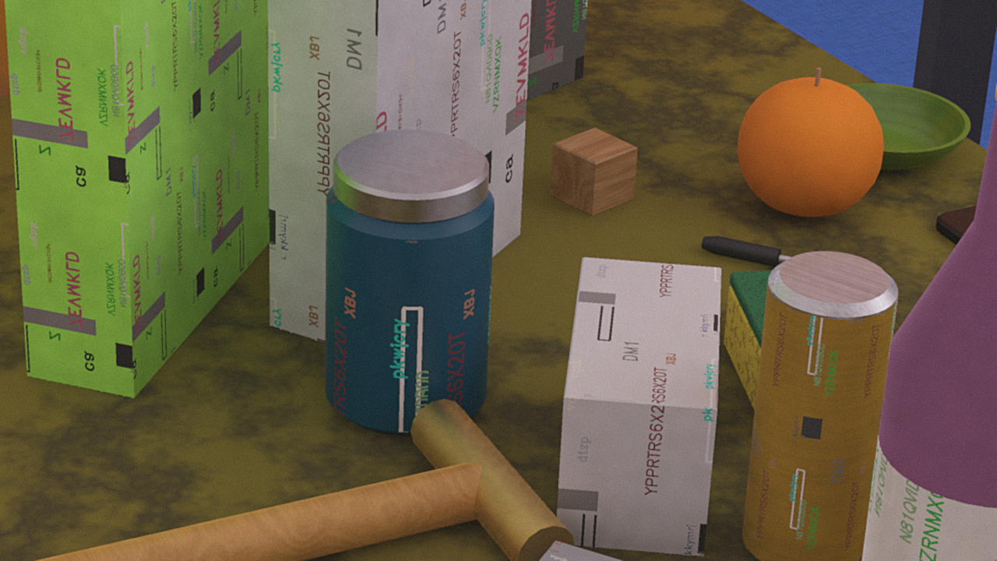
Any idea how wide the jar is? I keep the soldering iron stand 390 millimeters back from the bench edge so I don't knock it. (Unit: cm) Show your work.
Distance ~ 113.1 cm
Edges: (326, 282), (491, 283)
Span in the image = sqrt((491 - 326)**2 + (283 - 282)**2) = 165 px
Focal length ~ 2500 px
Real span = distance * span in the image / focal length = 113.1 * 165 / 2500 = 7.5 cm
